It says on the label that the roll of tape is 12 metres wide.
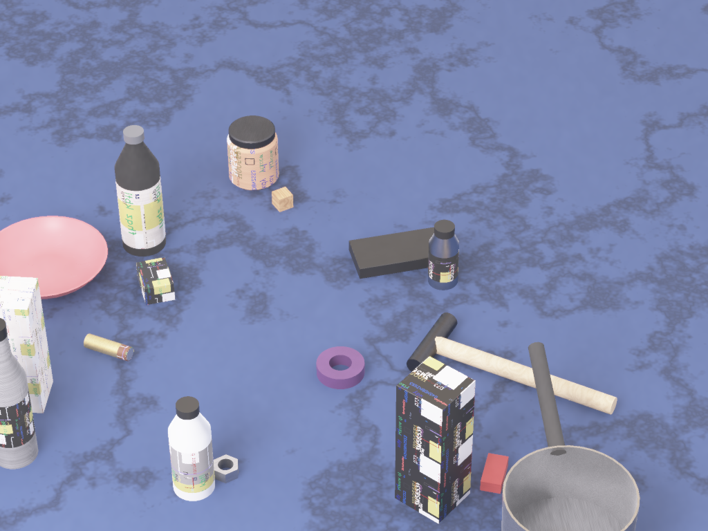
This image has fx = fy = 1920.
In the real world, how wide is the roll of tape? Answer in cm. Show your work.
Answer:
12 metres can't be right, so I'll go by the picture.
Depth ~ 267.4 cm
Endpoints: (317, 367), (364, 367)
Size in pixels = 364 - 317 = 47 px
Real size = depth * size in pixels / focal length = 267.4 * 47 / 1920 = 6.5 cm
